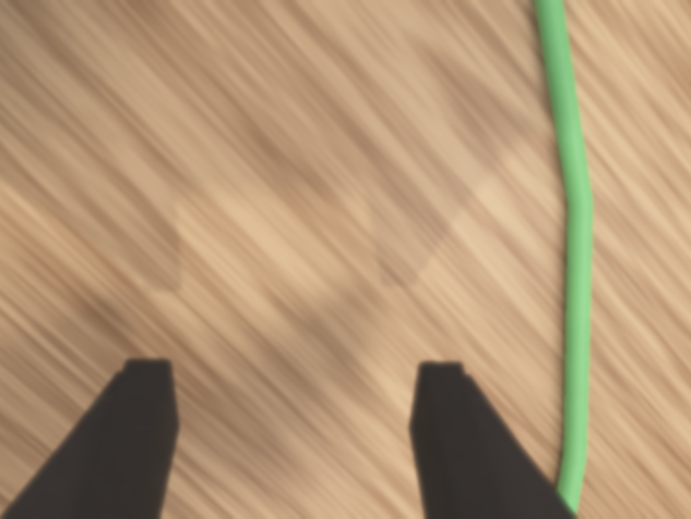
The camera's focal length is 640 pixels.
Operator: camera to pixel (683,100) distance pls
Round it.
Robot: 10 cm
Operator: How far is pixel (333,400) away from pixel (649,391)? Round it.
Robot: 5 cm
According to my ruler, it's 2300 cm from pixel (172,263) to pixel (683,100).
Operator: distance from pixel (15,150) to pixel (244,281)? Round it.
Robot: 4 cm
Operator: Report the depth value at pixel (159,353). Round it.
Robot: 10 cm
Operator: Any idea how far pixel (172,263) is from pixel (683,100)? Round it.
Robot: I think there's been a mix-up: it looks like 8 cm, not 2300 cm.
